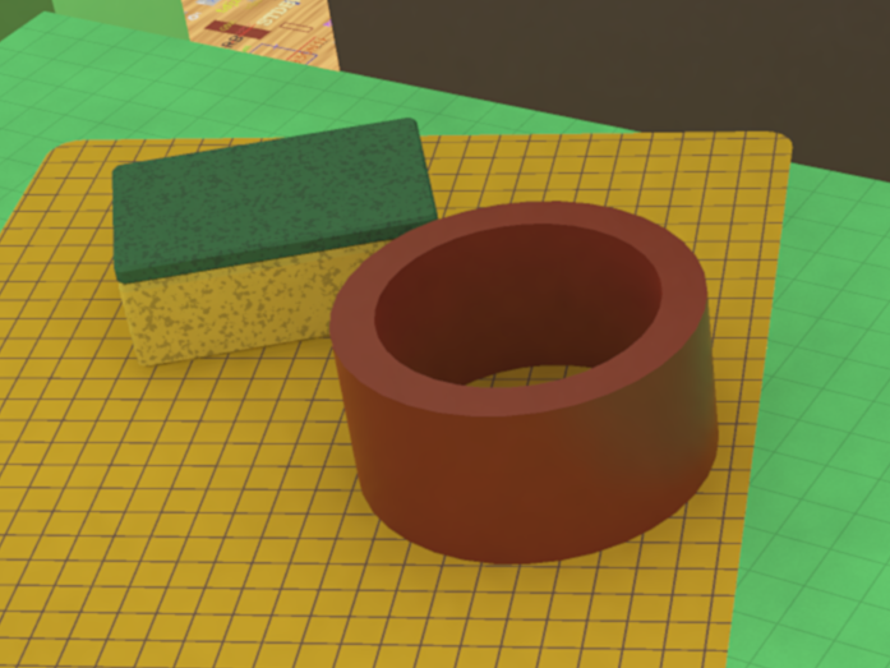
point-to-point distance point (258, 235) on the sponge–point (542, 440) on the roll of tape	6 inches
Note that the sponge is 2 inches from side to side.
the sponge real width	2 inches
